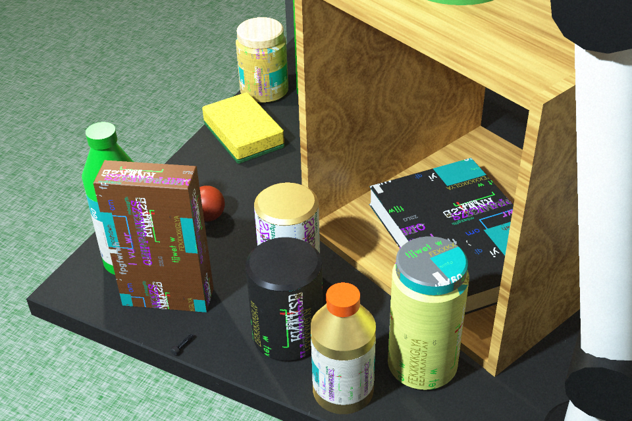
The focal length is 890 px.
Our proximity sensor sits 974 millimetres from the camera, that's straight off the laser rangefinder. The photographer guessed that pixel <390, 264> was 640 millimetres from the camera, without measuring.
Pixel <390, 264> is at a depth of 989 millimetres.
